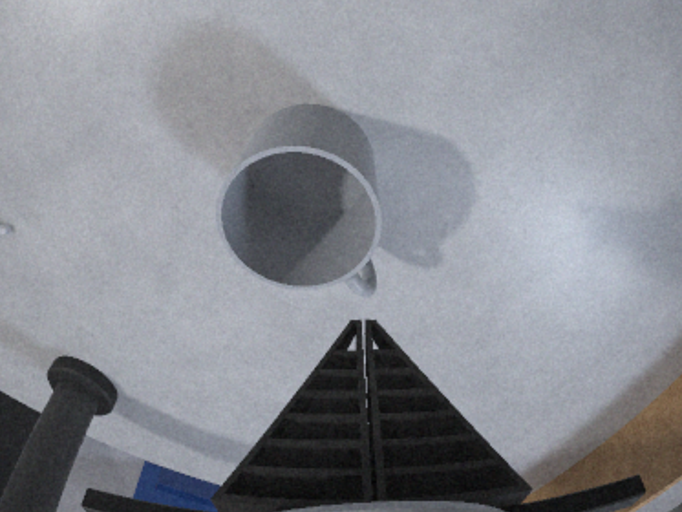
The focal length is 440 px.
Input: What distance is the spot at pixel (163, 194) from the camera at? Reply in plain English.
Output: The spot at pixel (163, 194) is at a depth of 302 millimeters.
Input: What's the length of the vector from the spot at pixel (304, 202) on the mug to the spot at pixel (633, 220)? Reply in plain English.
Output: A straight line from the spot at pixel (304, 202) on the mug to the spot at pixel (633, 220) would be 270 millimeters long.
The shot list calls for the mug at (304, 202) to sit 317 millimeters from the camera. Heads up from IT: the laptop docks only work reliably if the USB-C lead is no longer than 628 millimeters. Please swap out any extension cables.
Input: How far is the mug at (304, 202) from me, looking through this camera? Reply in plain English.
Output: The camera is separated from the mug at (304, 202) by 298 millimeters.
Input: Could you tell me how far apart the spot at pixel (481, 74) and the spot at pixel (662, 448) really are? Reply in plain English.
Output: The 3D distance between the spot at pixel (481, 74) and the spot at pixel (662, 448) comes to 525 millimeters.
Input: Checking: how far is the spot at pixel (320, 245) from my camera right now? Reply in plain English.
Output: The z-distance from the camera to the spot at pixel (320, 245) is 280 millimeters.
